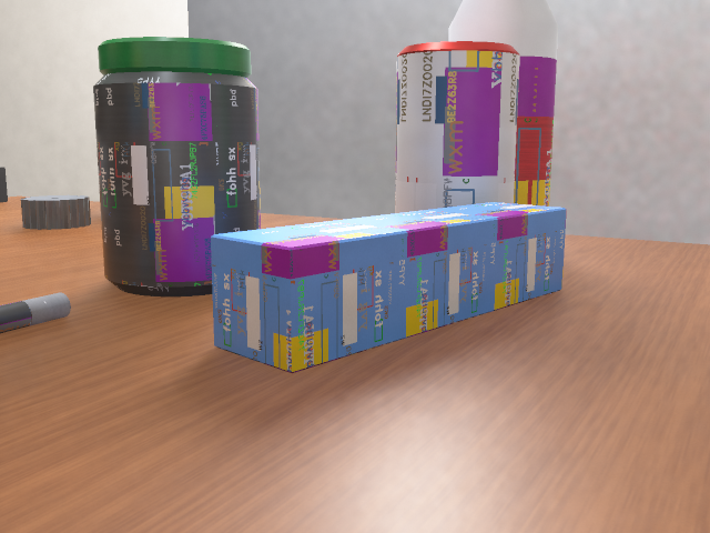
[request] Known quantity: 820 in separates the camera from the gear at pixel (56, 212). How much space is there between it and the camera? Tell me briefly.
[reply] 820 in can't be right. It looks like about 23 in.
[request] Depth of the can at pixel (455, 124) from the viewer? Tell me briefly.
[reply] The can at pixel (455, 124) sits about 14 in away.
